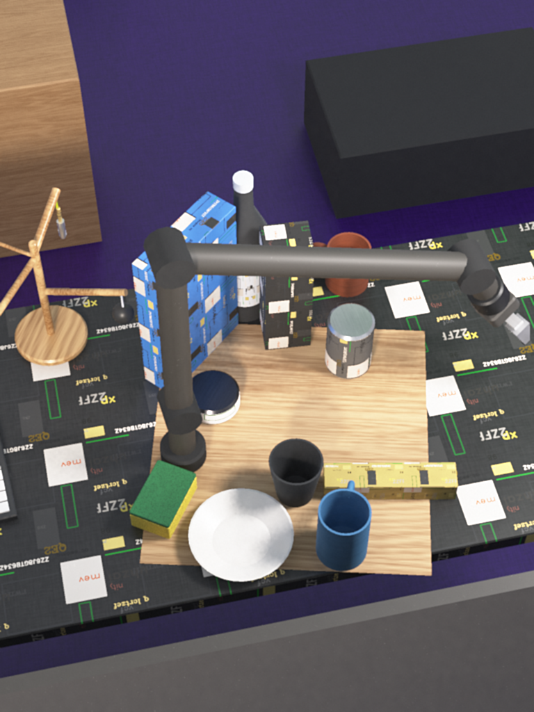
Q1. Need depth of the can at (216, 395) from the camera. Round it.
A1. About 2.1 m.

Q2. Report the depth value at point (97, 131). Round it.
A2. About 3.8 m.

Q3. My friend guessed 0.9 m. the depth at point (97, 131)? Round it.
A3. About 3.8 m.

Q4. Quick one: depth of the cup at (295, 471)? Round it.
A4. About 2.1 m.

